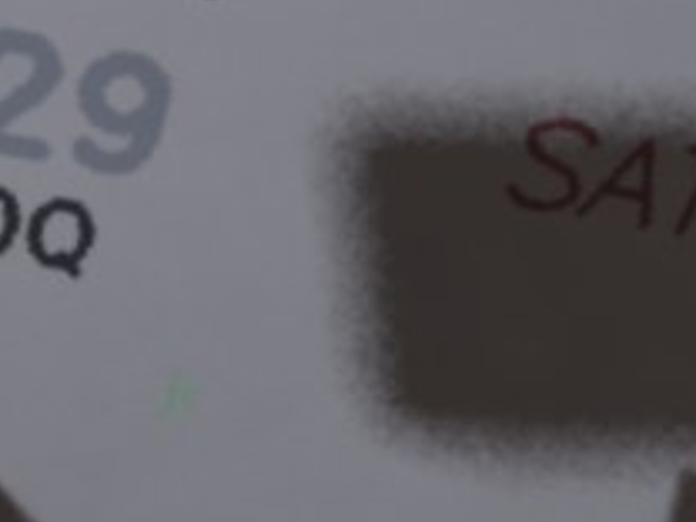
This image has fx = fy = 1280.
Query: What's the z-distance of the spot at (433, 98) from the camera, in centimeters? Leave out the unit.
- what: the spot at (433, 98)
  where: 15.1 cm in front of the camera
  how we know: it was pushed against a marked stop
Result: 15.1
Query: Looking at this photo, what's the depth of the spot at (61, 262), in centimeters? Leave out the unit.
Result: 15.6
